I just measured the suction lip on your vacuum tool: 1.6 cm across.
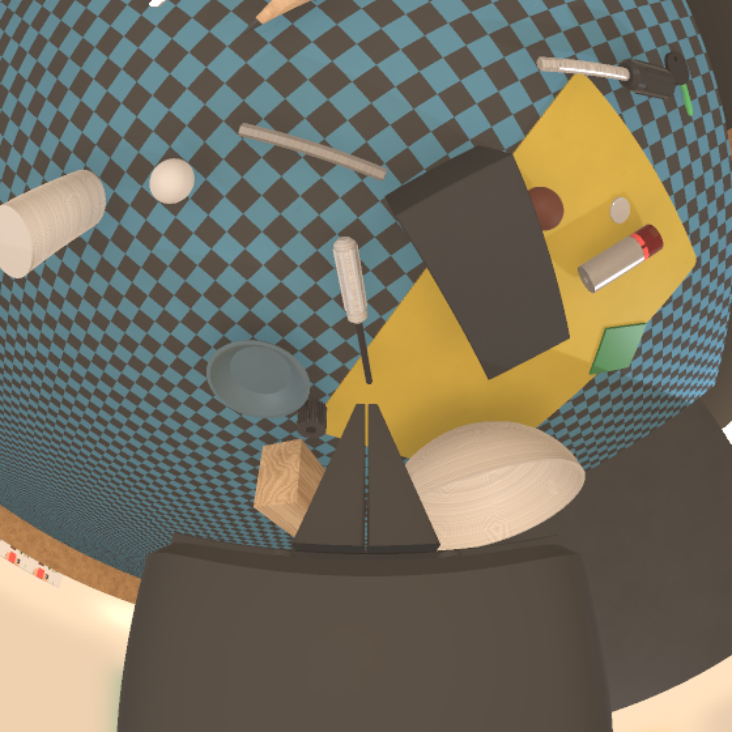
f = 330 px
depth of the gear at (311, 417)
24.7 cm
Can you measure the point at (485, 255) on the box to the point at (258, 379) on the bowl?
18 cm
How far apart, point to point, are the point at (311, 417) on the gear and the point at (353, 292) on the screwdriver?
10.6 cm
